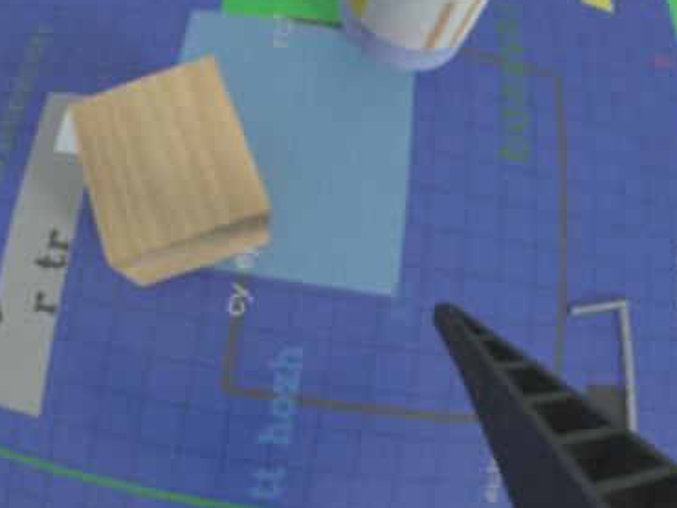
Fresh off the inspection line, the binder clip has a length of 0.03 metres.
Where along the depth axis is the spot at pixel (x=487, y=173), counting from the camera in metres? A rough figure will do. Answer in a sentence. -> I'd say 0.19 metres.
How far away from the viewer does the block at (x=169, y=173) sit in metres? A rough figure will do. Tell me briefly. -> Depth: 0.13 metres.
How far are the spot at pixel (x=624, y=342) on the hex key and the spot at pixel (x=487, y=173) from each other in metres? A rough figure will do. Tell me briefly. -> Close to 0.08 metres.
